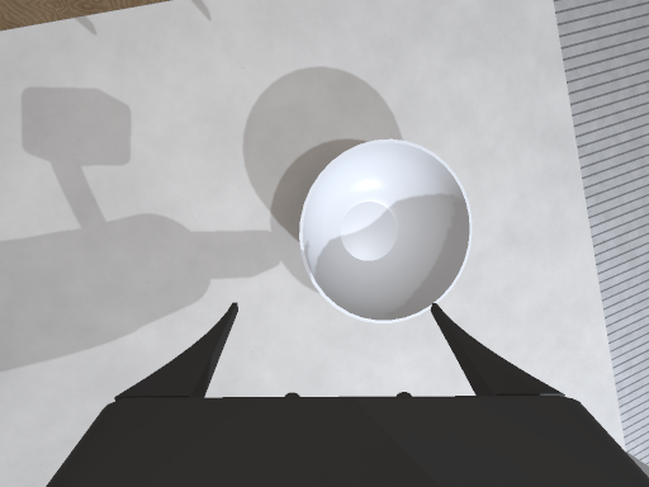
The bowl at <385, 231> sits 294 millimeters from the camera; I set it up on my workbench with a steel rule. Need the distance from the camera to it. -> 294 millimeters
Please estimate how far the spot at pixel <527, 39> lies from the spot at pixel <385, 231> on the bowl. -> approx. 291 millimeters
